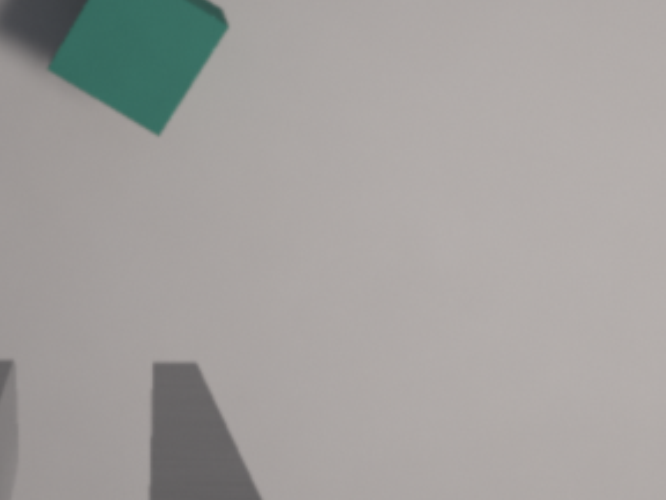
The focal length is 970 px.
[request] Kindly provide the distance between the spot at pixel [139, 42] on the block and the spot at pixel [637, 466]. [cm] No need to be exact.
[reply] 36
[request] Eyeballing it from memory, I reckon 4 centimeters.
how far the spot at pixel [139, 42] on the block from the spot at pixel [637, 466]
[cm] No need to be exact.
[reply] 36
